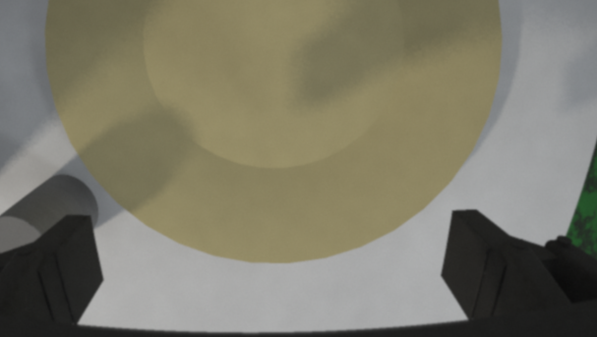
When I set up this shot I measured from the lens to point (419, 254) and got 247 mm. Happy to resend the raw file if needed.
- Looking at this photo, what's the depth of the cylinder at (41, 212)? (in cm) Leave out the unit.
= 17.5
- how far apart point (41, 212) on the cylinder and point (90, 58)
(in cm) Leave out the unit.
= 7.9
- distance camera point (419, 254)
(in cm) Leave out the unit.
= 24.7
